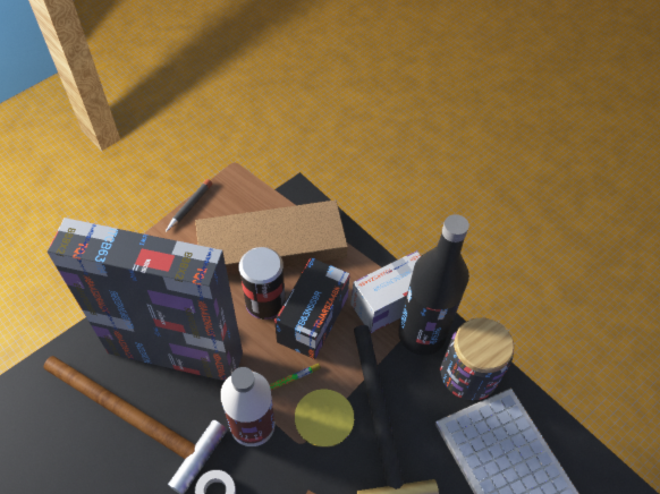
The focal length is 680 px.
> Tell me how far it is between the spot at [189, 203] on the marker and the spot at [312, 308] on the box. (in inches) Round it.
13
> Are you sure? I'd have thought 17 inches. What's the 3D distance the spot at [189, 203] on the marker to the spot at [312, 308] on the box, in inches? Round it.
13
